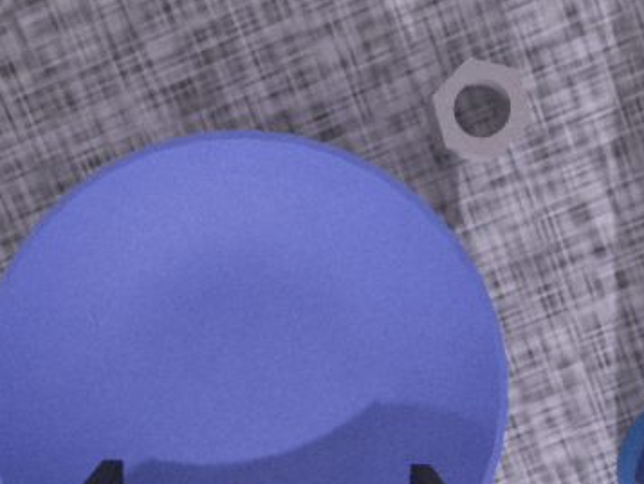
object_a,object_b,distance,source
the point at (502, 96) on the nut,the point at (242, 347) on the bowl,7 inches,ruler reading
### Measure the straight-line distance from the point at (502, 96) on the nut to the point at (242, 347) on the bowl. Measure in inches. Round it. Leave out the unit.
7

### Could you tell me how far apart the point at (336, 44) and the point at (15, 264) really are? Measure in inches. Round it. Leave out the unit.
7

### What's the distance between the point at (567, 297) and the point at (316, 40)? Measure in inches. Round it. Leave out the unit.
7

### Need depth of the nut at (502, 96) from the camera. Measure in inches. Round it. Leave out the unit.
14

